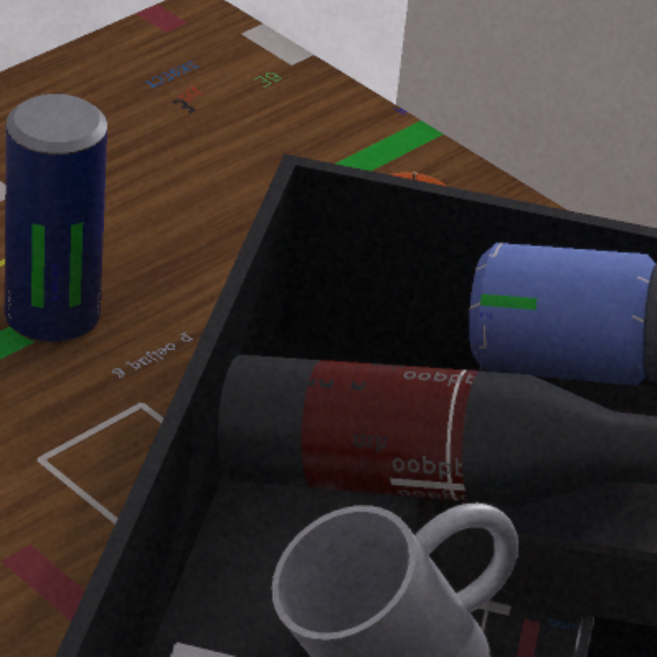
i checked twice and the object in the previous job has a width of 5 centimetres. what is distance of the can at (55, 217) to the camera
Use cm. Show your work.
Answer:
Physical span ≈ 5.2 cm
Endpoints: (5, 218), (103, 218)
Span in pixels = 103 − 5 = 98 px
Focal length ≈ 2670 px
Distance from the camera = focal length × physical span ÷ span in pixels = 2670 × 5.2 ÷ 98 = 141.7 cm
